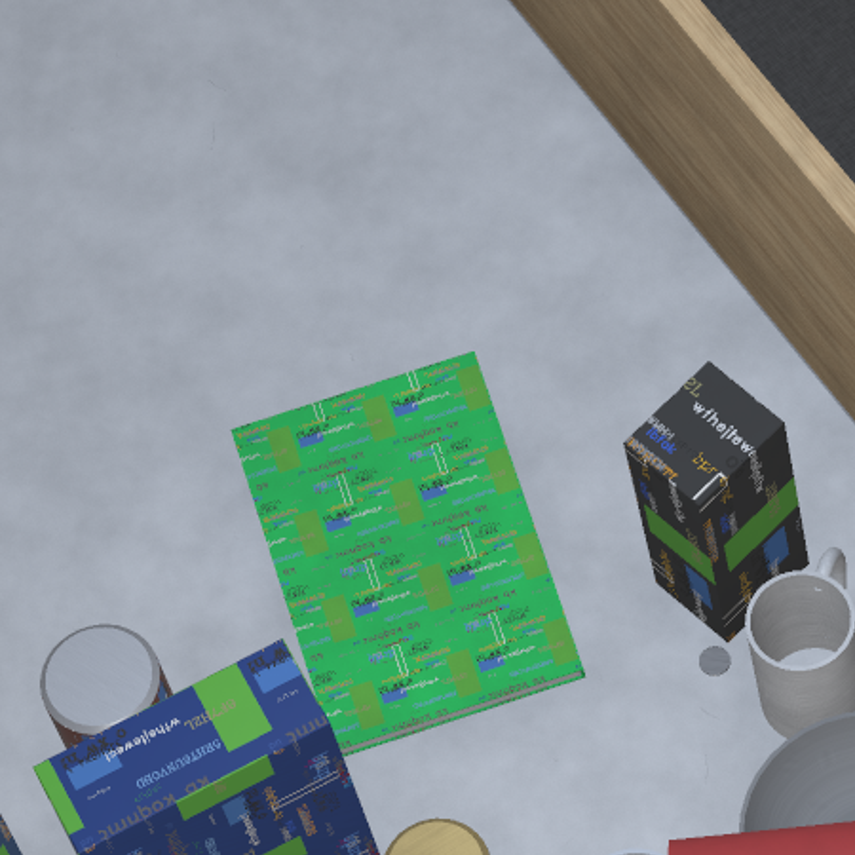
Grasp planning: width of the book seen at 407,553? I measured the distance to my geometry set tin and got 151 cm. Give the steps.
Distance from the camera ≈ 352.5 cm
Edges: (284, 594), (528, 514)
Apparent size = sqrt((528 - 284)^2 + (594 - 514)^2) = 257 px
Focal length ≈ 5550 px
Real size = distance from the camera * apparent size / focal length = 352.5 * 257 / 5550 = 16.3 cm
